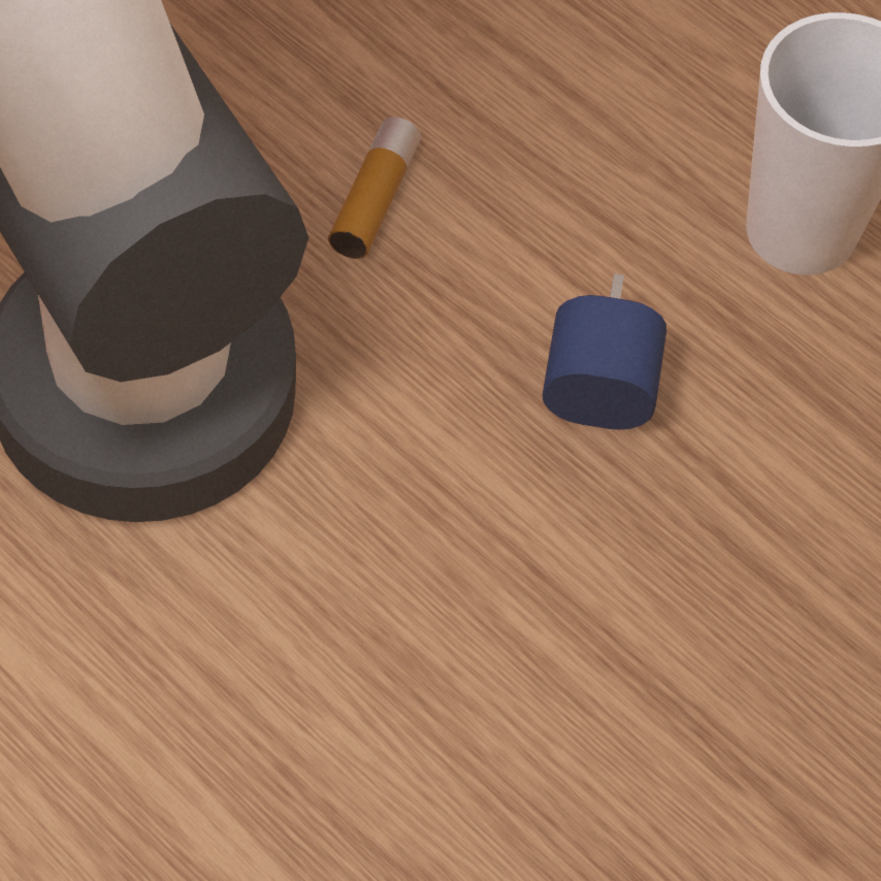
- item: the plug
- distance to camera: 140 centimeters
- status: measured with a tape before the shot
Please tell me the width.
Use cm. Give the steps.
Depth = 140.0 cm, as given
Opposite edges: (551, 341), (661, 359)
Size in pixels = sqrt((661 - 551)^2 + (359 - 341)^2) = 111 px
Focal length ≈ 2510 px
Real size = depth * size in pixels / focal length = 140.0 * 111 / 2510 = 6.2 cm
